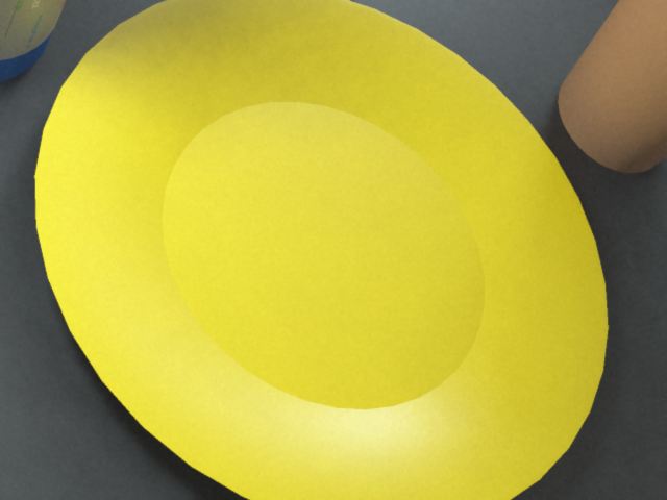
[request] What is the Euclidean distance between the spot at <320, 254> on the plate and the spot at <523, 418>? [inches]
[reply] 3.9
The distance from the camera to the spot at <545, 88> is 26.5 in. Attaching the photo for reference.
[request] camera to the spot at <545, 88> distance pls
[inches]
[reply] 26.5
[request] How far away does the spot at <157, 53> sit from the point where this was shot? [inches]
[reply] 22.7
